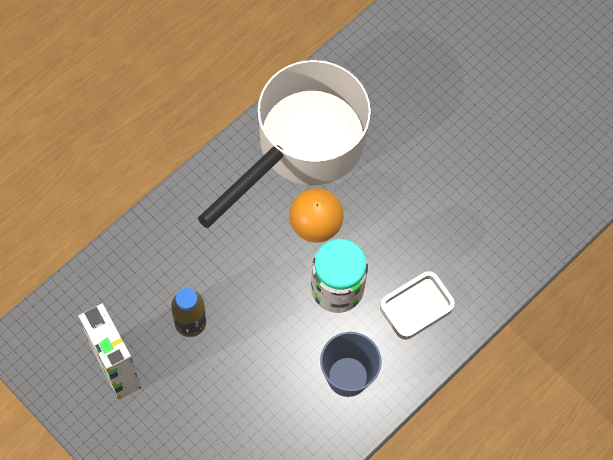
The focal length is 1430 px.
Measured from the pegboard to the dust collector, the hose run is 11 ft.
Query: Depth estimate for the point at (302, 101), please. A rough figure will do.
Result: roughly 7 ft
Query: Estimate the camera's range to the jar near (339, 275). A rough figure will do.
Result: roughly 7 ft
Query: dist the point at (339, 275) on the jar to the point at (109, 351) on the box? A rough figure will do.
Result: roughly 1 ft
